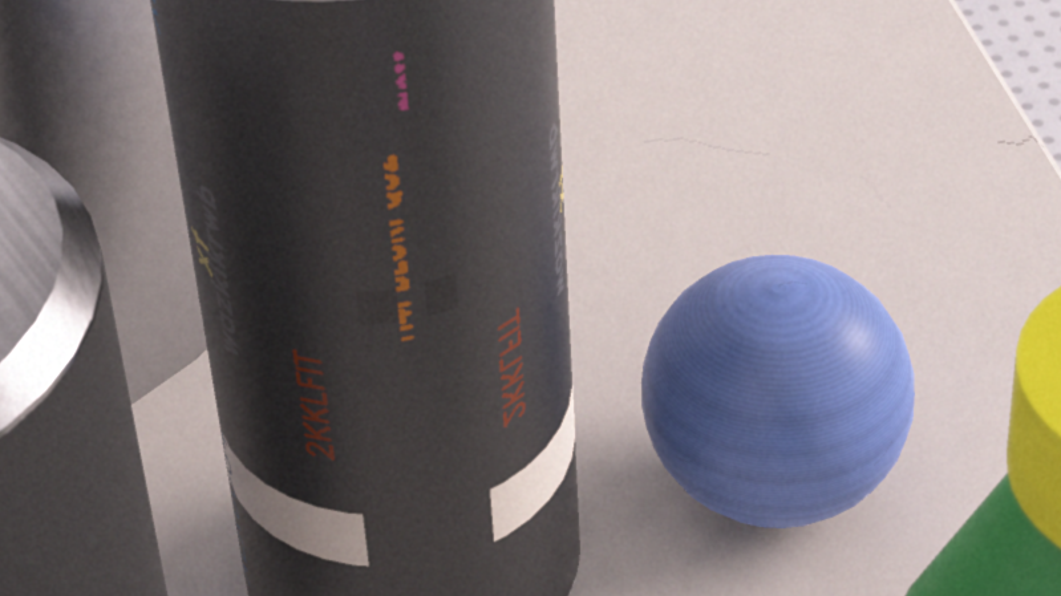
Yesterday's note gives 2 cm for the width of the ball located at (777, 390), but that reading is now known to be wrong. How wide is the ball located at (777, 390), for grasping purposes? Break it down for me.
Distance from the camera ~ 40.1 cm
Edges: (642, 391), (914, 391)
Size in the image = 914 - 642 = 272 px
Focal length ~ 2590 px
Actual size = distance from the camera * size in the image / focal length = 40.1 * 272 / 2590 = 4.2 cm
